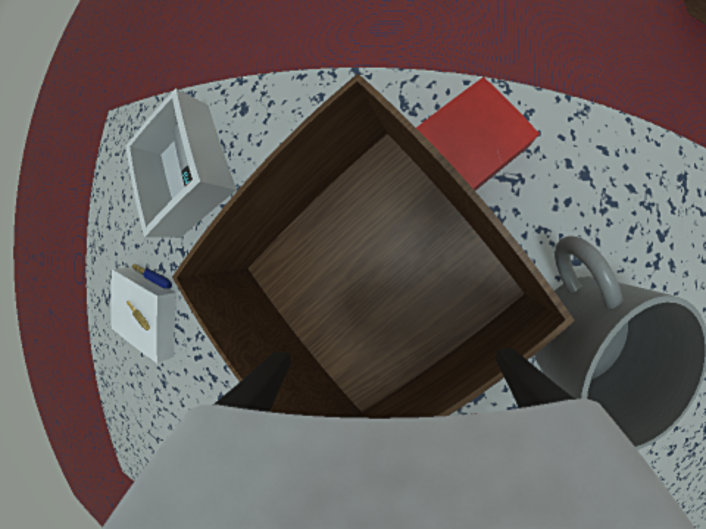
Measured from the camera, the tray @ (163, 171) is 10.8 inches away.
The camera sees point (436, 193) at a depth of 7.8 inches.
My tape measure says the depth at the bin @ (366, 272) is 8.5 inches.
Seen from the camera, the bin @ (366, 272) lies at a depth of 8.5 inches.
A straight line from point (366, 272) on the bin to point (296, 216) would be 2.7 inches long.
